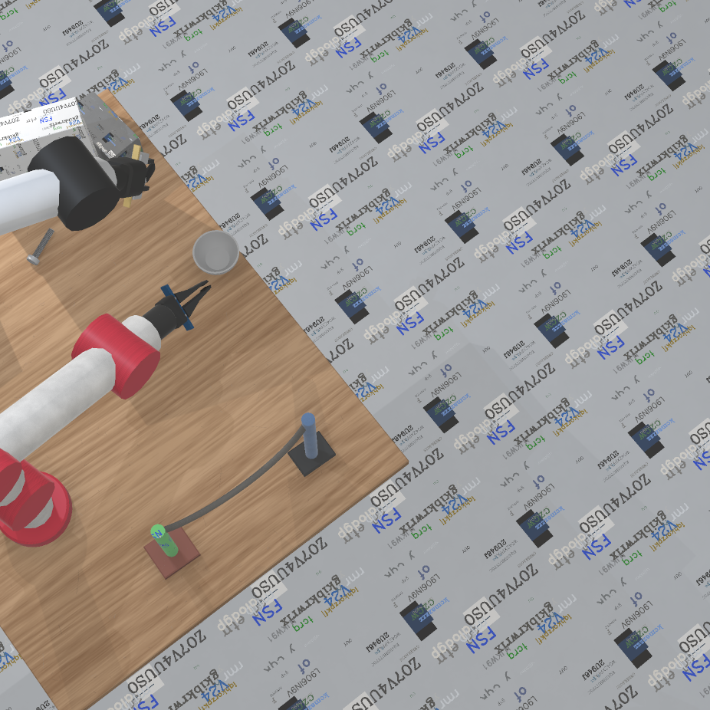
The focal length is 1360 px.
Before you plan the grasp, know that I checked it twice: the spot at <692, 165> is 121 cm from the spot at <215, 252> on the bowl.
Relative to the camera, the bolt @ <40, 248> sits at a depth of 186 cm.
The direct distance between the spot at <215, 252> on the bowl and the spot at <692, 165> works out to 121 cm.
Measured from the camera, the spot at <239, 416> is 180 cm away.
